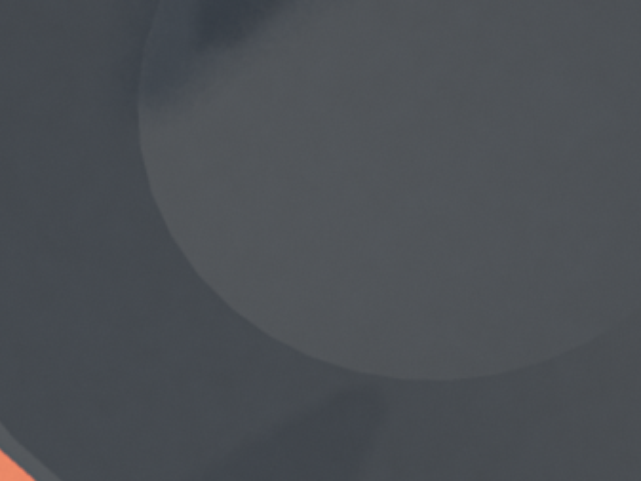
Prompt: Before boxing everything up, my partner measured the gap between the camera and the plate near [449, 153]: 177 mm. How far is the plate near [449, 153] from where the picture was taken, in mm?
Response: 177 mm

